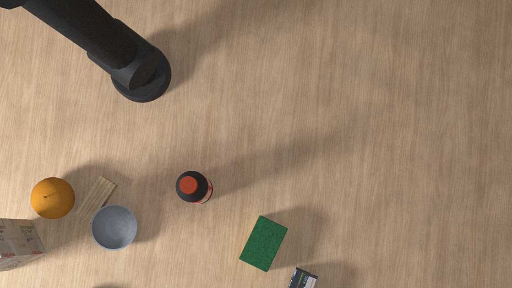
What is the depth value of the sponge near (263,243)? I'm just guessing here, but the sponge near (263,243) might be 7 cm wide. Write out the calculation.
Physical span ≈ 5.6 cm
Endpoints: (249, 237), (277, 250)
Span in the image = √((277 − 249)² + (250 − 237)²) = 31 px
Focal length ≈ 670 px
Depth = focal length × physical span / span in the image = 670 × 5.6 / 31 = 121.0 cm
